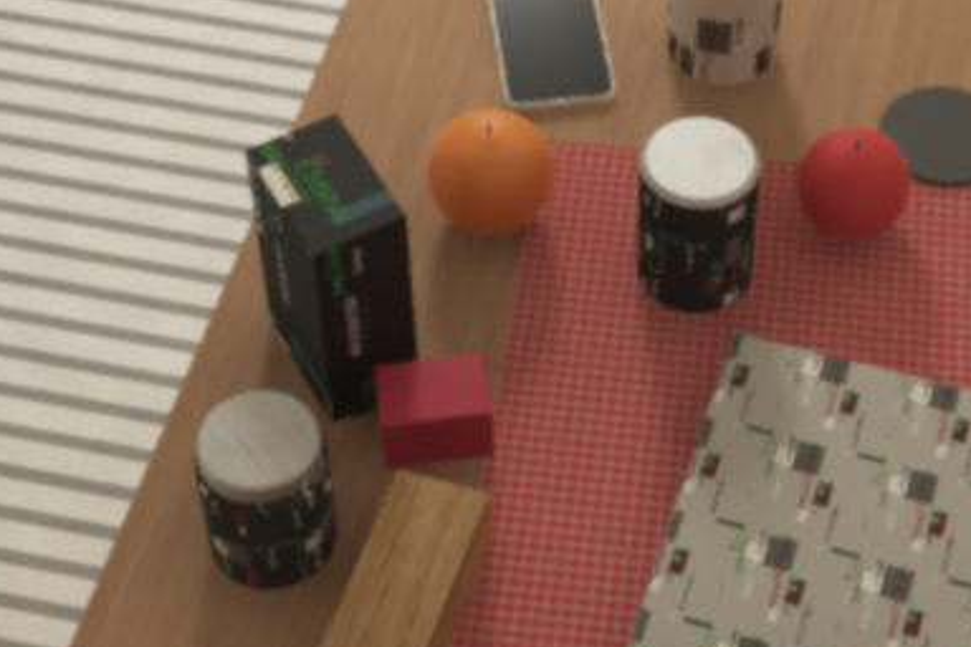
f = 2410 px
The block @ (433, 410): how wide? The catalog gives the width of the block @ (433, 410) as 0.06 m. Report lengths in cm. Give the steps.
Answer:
Actual span ≈ 6.0 cm (as stated)
No estimate is needed, so the answer is 6.0 cm.
